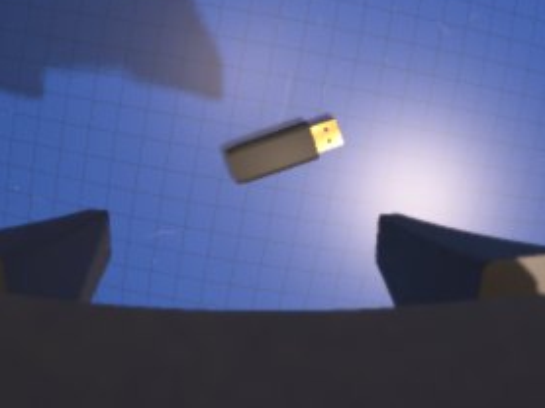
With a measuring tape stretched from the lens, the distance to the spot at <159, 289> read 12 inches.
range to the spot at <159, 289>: 12 inches
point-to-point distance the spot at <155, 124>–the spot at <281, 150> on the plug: 3 inches
